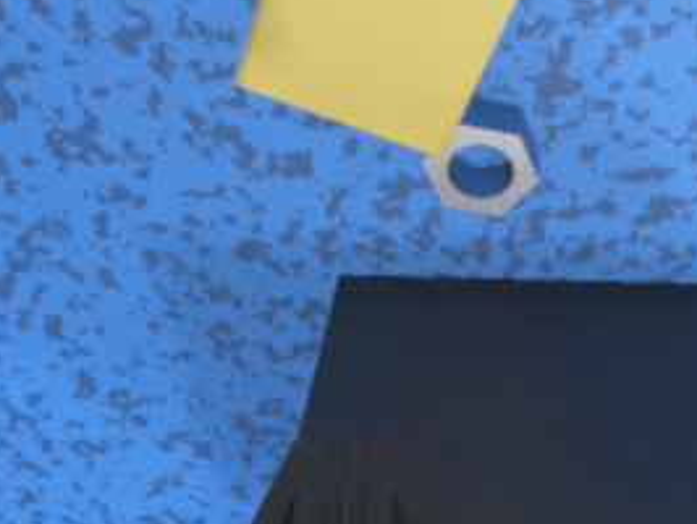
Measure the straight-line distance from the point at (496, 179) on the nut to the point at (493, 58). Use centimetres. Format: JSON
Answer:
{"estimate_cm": 2.5}
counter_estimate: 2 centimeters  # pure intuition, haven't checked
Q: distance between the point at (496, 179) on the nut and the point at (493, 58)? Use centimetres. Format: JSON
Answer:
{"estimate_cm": 2.5}
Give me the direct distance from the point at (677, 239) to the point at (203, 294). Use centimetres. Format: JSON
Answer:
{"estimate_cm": 10.5}
